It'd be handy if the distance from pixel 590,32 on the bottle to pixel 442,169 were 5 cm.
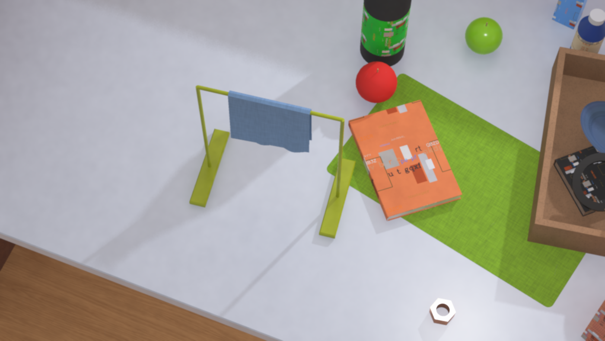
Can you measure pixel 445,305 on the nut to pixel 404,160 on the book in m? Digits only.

0.29

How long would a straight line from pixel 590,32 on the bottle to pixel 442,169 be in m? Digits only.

0.39

